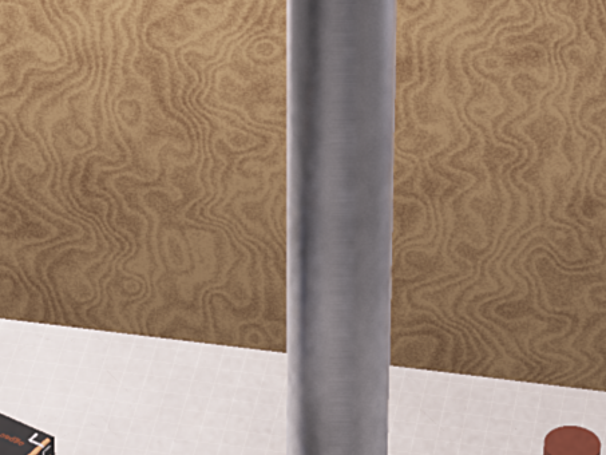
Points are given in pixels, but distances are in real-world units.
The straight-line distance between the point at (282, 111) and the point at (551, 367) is 0.8 feet.
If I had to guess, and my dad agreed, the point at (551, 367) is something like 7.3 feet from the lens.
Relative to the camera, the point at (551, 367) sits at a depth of 8 feet.
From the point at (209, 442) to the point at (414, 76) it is 0.9 feet.
